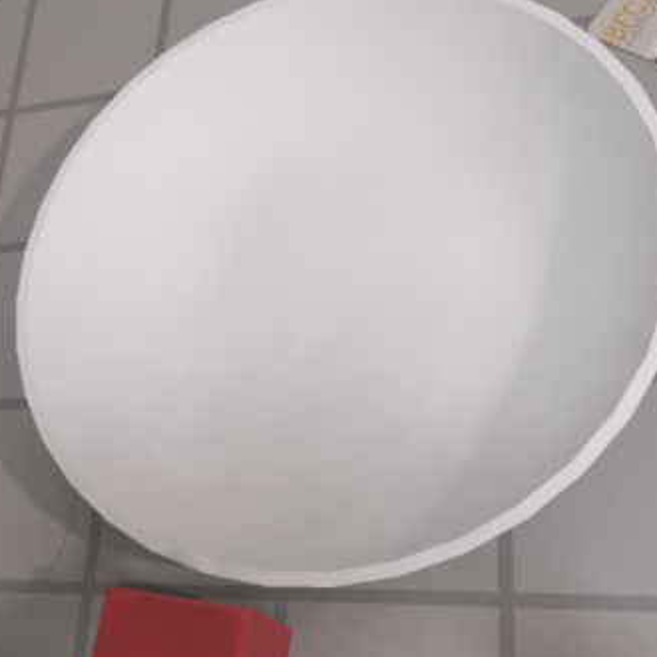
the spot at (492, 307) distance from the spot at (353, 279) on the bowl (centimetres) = 4
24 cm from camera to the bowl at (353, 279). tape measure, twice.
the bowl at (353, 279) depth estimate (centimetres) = 24
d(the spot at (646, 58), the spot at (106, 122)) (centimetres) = 14
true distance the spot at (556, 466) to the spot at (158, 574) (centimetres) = 10
